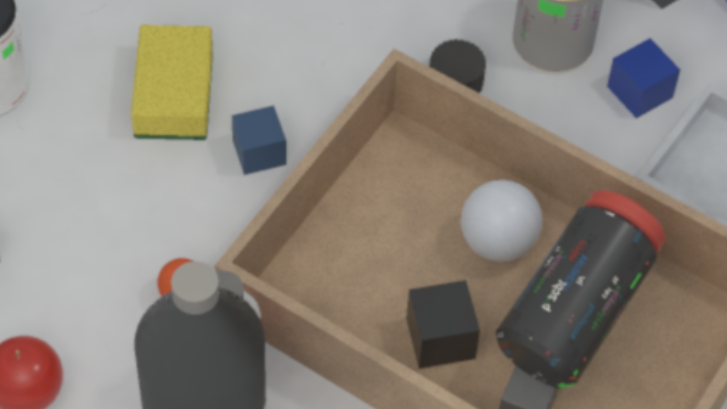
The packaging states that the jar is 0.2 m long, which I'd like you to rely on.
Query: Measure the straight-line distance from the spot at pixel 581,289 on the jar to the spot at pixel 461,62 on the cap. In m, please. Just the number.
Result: 0.39
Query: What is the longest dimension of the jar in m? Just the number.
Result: 0.2
